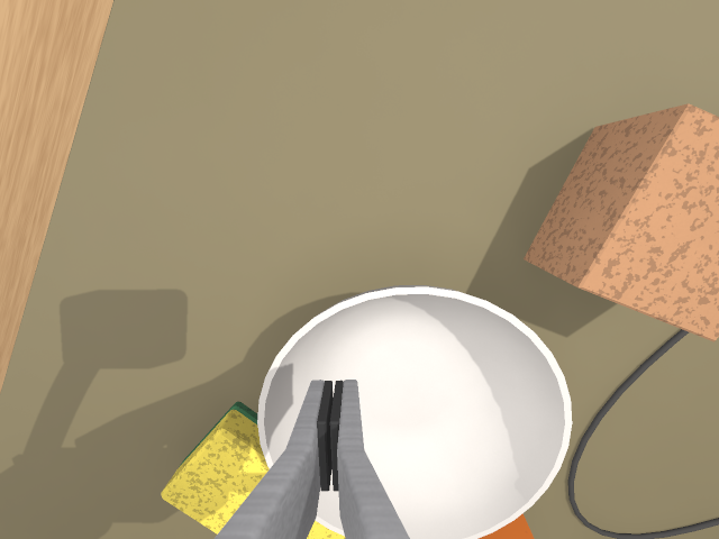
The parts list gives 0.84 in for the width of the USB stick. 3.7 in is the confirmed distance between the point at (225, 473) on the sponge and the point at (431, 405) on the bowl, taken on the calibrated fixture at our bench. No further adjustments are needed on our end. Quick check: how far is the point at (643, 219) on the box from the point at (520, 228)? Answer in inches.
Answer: Approx. 1.6 in
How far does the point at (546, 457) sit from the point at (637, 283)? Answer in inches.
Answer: Approx. 2.8 in
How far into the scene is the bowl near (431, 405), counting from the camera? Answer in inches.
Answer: Approx. 5.8 in
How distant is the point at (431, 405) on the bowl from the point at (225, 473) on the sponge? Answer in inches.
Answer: 3.7 in
